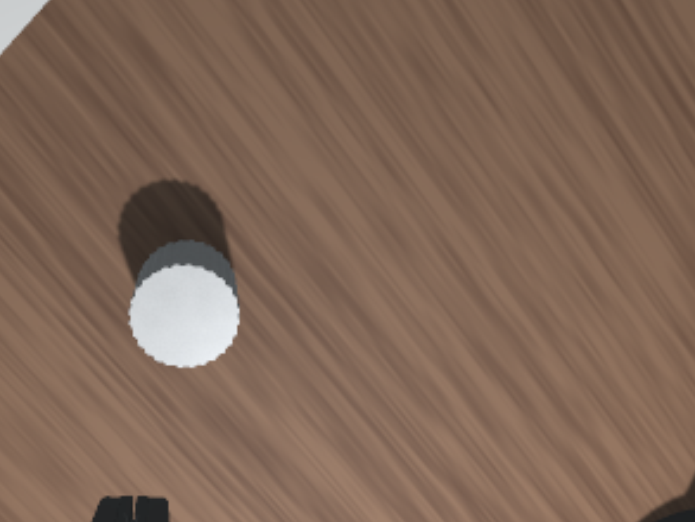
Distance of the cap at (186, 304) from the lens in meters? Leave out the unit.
0.21
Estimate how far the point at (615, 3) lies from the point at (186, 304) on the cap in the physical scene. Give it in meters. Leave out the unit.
0.184
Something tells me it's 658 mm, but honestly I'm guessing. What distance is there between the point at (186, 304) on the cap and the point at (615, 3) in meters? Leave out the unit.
0.184
